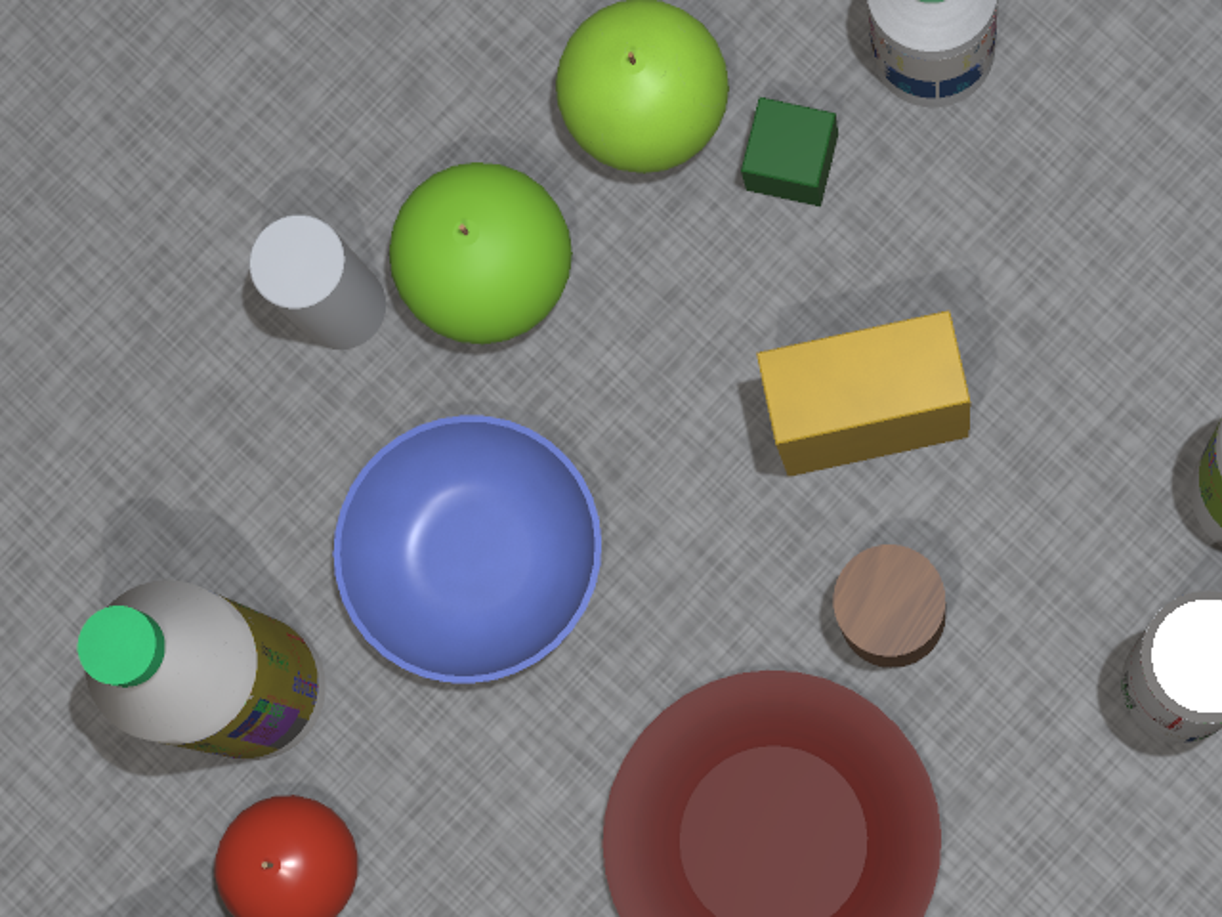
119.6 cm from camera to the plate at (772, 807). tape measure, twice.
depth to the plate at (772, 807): 119.6 cm.
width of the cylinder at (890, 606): 4.7 cm.
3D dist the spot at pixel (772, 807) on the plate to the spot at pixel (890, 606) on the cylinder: 11.3 cm.
